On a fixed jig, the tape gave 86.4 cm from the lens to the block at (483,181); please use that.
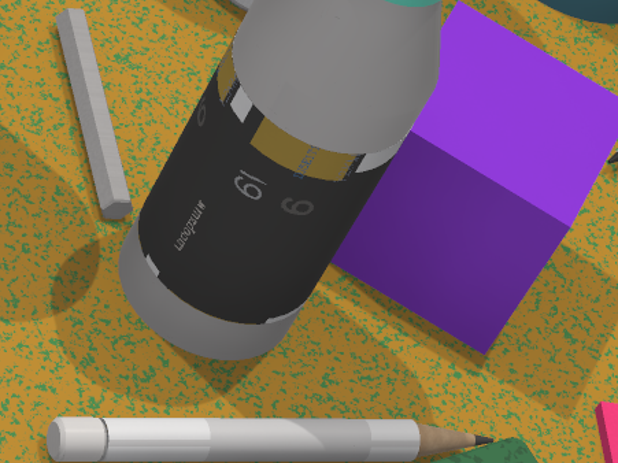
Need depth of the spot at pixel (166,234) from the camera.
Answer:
The spot at pixel (166,234) is at a depth of 84.6 cm.
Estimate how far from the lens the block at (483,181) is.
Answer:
In camera coordinates, the block at (483,181) has a depth of 86.4 cm.
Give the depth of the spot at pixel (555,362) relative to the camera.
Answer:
The camera sees the spot at pixel (555,362) at a depth of 90.6 cm.
